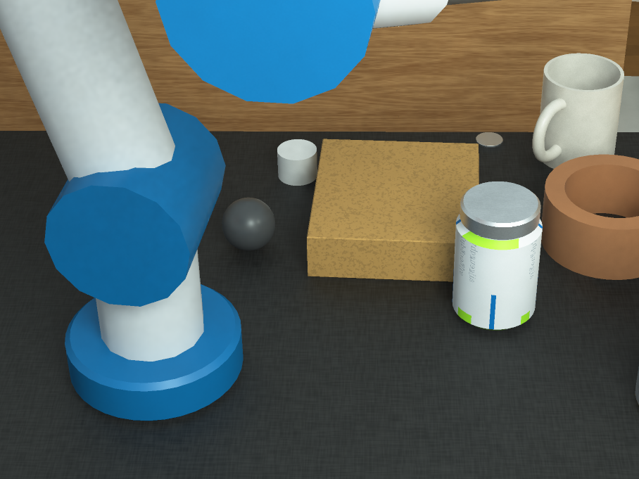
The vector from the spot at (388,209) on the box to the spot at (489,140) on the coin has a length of 190 mm.
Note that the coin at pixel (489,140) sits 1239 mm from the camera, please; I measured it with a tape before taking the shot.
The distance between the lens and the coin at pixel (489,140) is 1239 mm.
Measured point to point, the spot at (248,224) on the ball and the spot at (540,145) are 259 mm apart.
